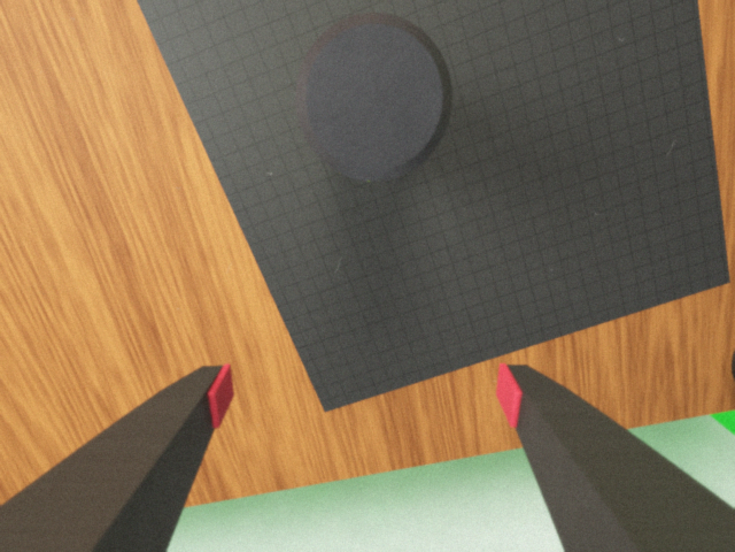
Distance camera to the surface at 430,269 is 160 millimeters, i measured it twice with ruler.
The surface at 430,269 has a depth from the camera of 160 millimeters.
